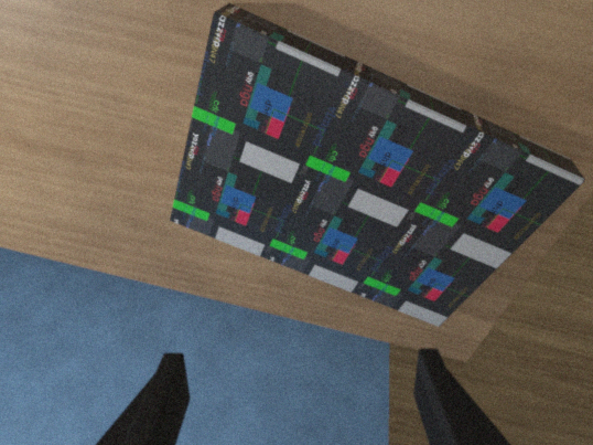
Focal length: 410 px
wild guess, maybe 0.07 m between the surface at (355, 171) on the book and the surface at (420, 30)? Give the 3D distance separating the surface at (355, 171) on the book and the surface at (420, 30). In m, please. About 0.096 m.
